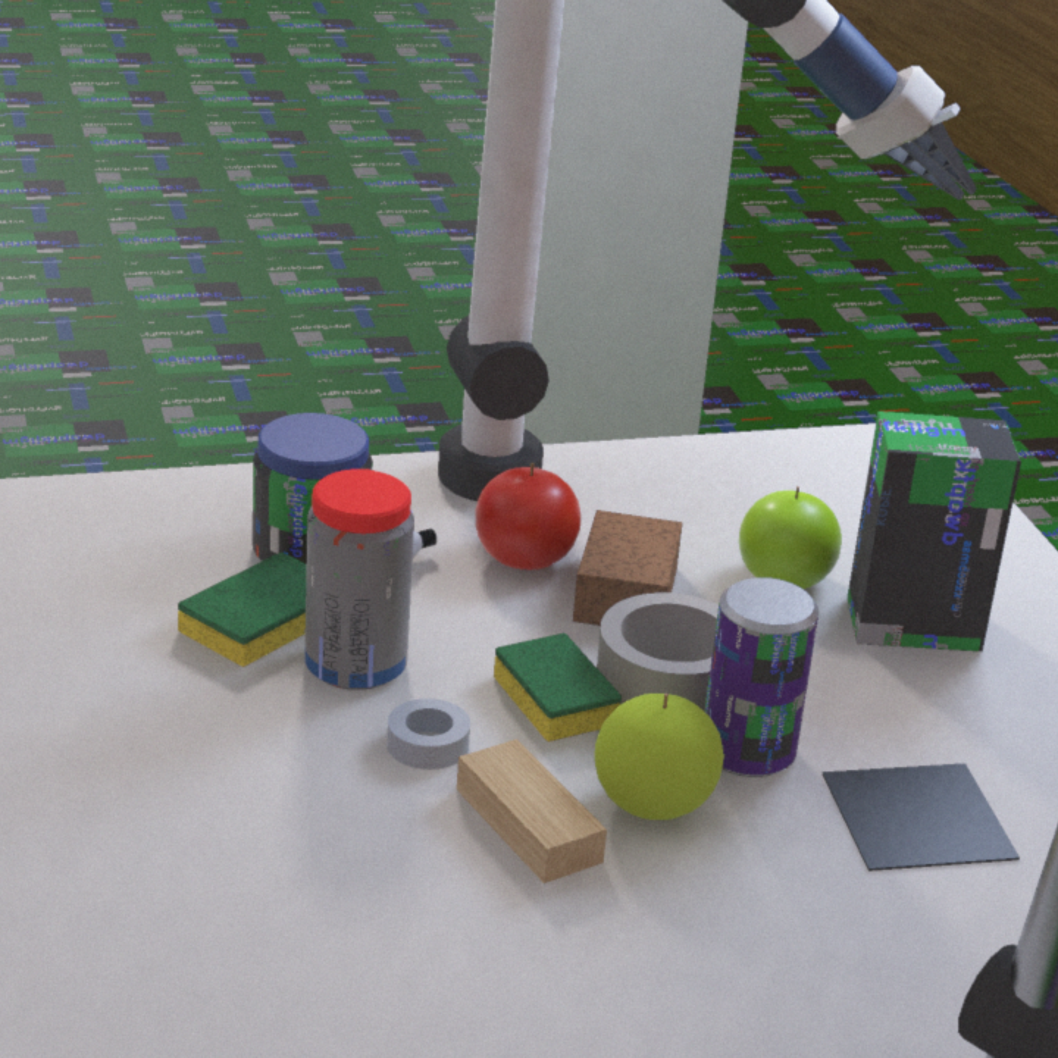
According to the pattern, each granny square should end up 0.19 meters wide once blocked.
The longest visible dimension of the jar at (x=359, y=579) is 0.15 meters.
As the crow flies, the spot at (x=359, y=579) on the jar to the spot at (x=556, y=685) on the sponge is 0.15 meters.
